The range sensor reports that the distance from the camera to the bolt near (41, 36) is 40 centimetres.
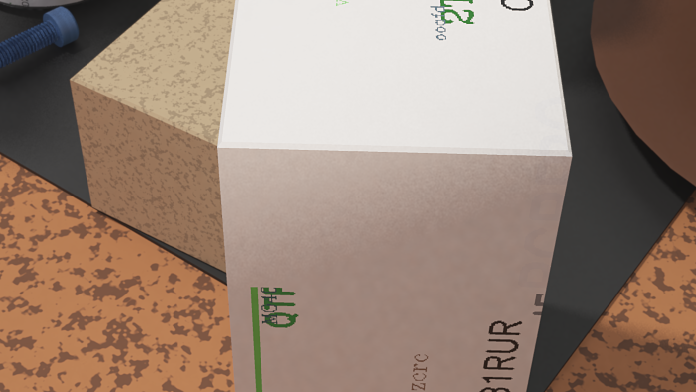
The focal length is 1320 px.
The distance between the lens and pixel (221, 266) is 34 centimetres.
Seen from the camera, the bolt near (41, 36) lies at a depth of 40 centimetres.
